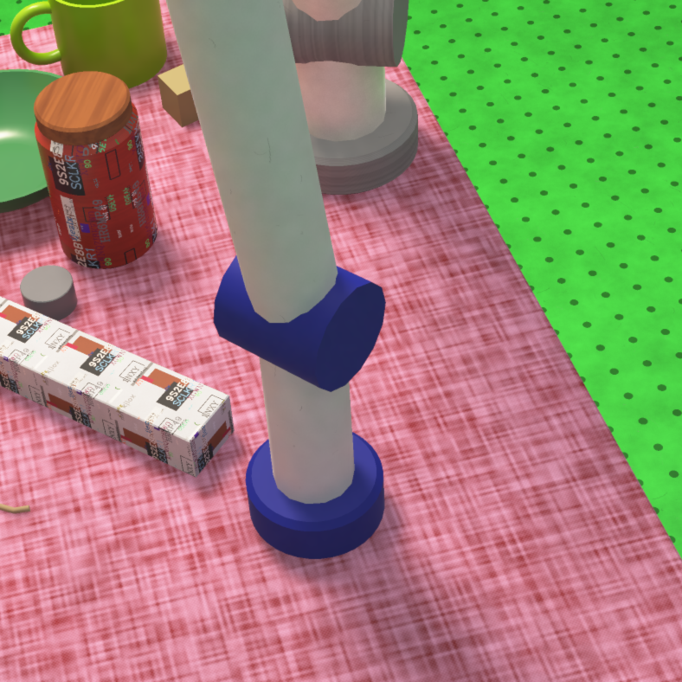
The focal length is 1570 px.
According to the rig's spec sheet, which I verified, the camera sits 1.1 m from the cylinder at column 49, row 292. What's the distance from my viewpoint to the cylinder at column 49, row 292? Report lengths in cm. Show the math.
Depth ≈ 110.0 cm (from the question)
There's nothing to calculate: the depth is 110.0 cm.
